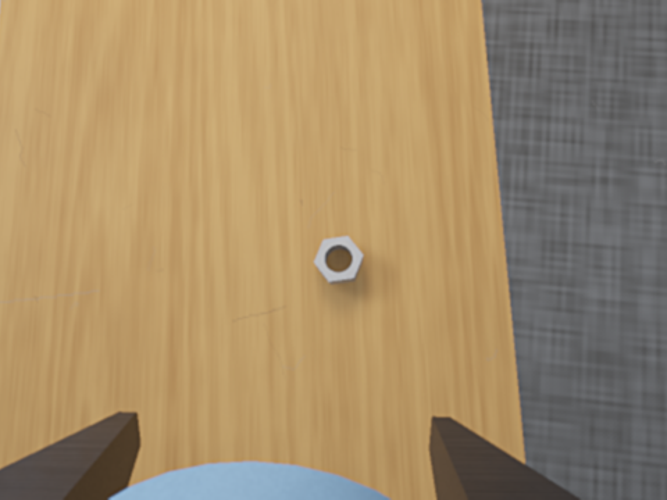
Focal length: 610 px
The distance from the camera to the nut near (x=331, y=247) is 0.276 m.
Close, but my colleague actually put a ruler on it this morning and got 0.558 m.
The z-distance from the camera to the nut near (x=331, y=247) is 0.558 m.
